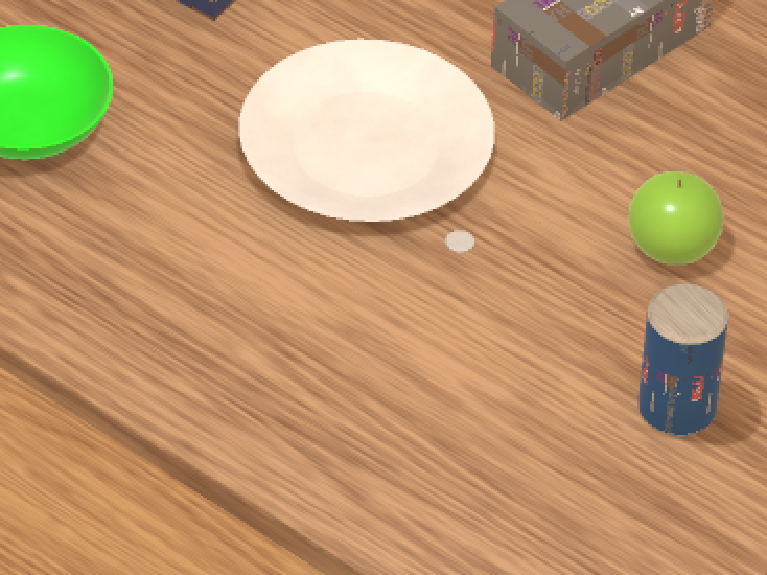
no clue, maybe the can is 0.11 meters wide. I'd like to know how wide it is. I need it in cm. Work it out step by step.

Distance ≈ 390.4 cm
Edge pixels: (644, 355), (721, 363)
Apparent span = √((721 − 644)² + (363 − 355)²) = 77 px
Focal length ≈ 4760 px
Physical span = distance × apparent span / focal length = 390.4 × 77 / 4760 = 6.3 cm
